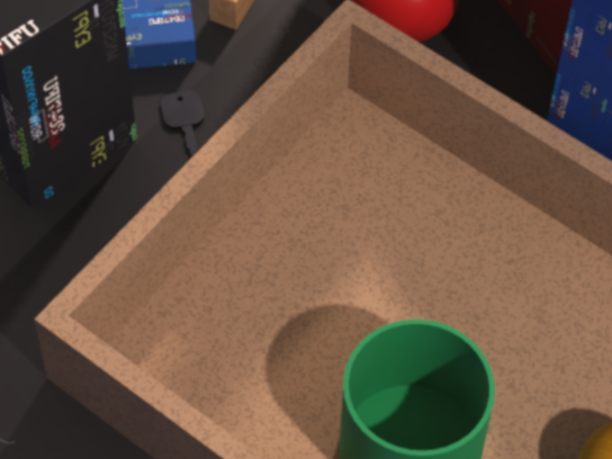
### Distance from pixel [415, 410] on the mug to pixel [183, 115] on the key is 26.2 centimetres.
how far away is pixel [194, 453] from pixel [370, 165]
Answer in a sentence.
A straight line from pixel [370, 165] to pixel [194, 453] would be 25.7 centimetres long.

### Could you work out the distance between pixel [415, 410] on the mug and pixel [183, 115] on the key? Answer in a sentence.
From pixel [415, 410] on the mug to pixel [183, 115] on the key it is 26.2 centimetres.

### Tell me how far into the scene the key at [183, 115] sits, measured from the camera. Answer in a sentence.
Measured from the camera, the key at [183, 115] is 128.1 centimetres away.

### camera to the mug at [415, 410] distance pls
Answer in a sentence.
The z-distance from the camera to the mug at [415, 410] is 116.8 centimetres.

